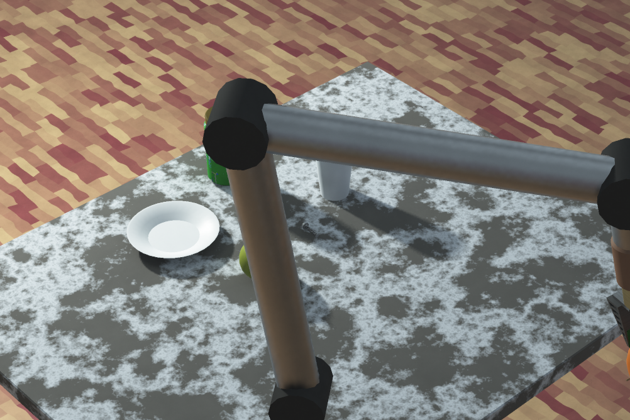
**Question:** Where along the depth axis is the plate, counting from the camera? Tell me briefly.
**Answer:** 2.5 metres from the camera.

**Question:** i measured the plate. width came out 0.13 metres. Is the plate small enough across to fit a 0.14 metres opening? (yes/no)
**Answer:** Yes

